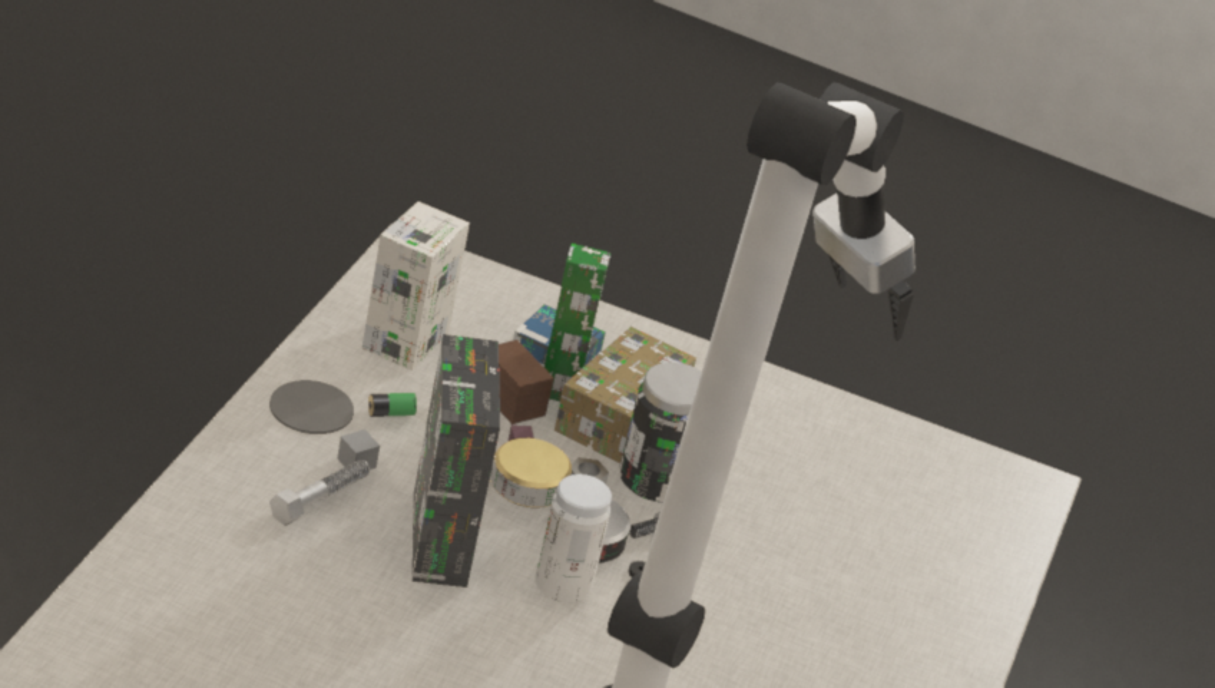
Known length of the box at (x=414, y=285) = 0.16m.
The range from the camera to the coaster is 2.5m.
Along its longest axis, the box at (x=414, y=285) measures 0.16m.
